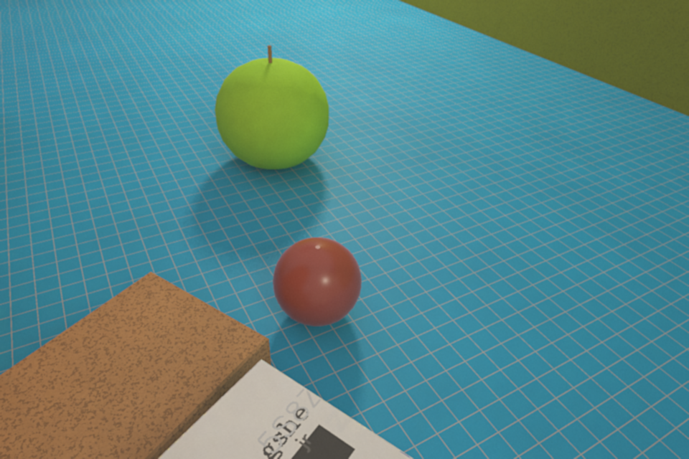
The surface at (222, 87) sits 0.305 m from the camera.
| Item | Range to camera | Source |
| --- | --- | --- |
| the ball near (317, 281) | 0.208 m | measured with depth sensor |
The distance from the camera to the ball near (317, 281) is 0.208 m.
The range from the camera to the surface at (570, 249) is 0.288 m.
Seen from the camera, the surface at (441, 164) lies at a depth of 0.363 m.
